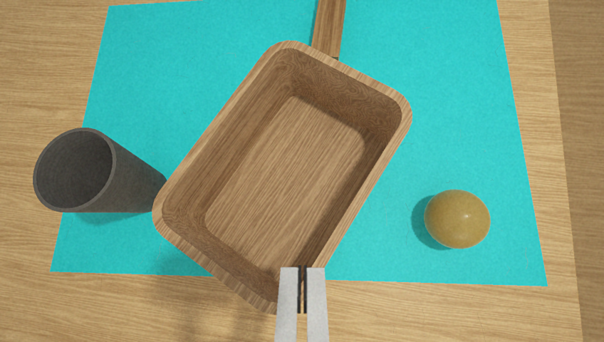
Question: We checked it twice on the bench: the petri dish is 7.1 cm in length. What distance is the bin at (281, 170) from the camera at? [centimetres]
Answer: 30.6 cm.

